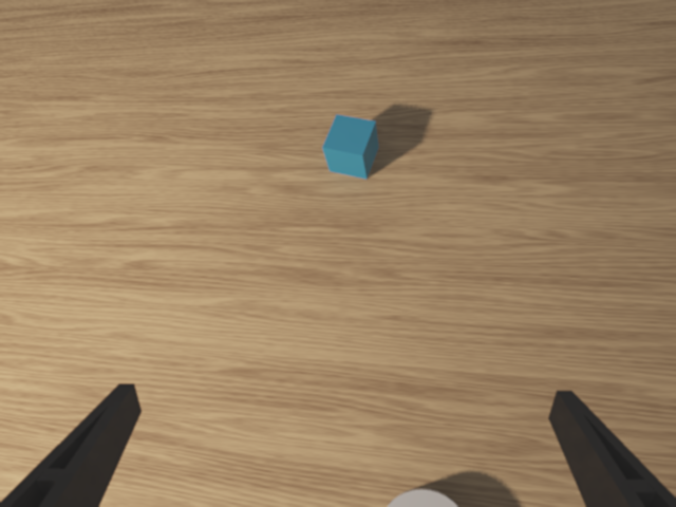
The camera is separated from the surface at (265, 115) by 38 centimeters.
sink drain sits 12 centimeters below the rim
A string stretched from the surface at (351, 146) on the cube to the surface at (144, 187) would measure 18 centimeters.
